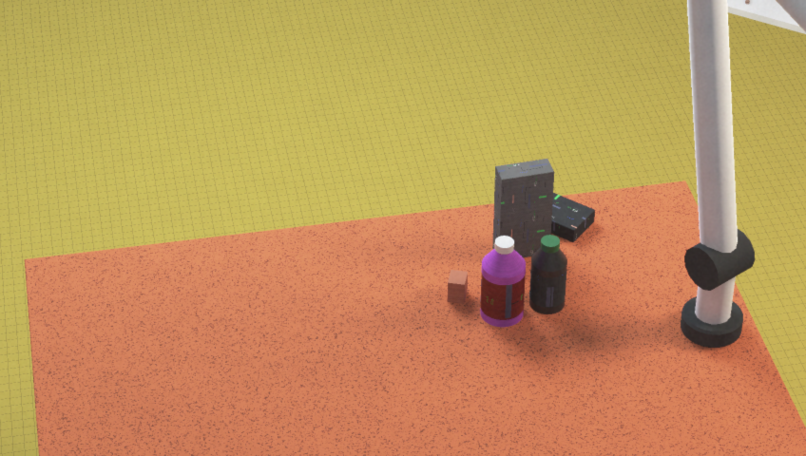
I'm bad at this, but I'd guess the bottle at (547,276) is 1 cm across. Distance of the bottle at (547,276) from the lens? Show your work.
Physical size ≈ 5.6 cm
Edge pixels: (530, 273), (565, 275)
Size in pixels = √((565 - 530)² + (275 - 273)²) = 35 px
Focal length ≈ 2070 px
Depth = focal length · physical size / size in pixels = 2070 · 5.6 / 35 = 331.2 cm
